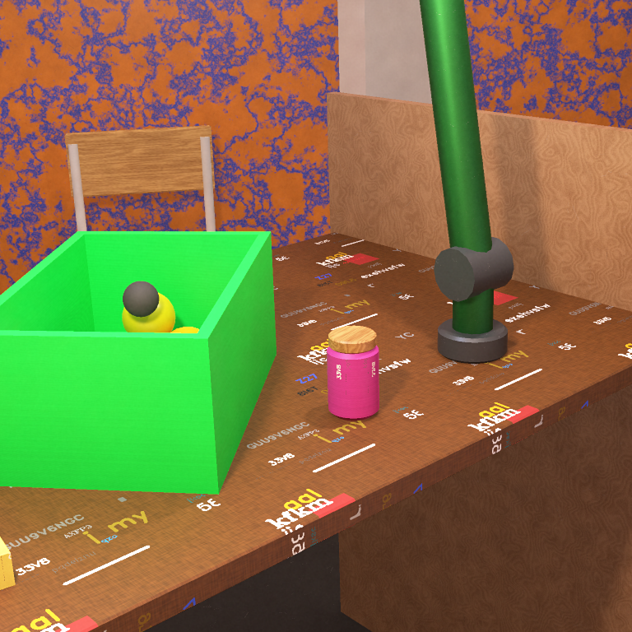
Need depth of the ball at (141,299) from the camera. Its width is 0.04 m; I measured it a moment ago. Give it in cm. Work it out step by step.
Real span = 4.0 cm (as stated)
Edge pixels: (123, 298), (158, 298)
Span in pixels = 158 - 123 = 35 px
Focal length ≈ 1070 px
Distance from the camera = focal length * real span / span in pixels = 1070 * 4.0 / 35 = 122.3 cm
